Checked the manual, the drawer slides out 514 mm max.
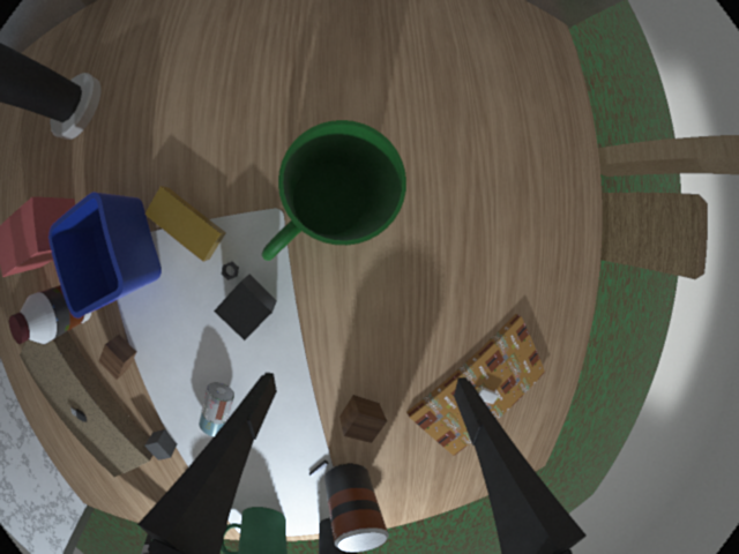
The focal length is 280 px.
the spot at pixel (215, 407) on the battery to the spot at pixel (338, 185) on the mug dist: 271 mm.
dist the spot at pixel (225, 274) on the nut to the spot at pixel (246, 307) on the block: 51 mm.
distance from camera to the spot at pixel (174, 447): 263 mm.
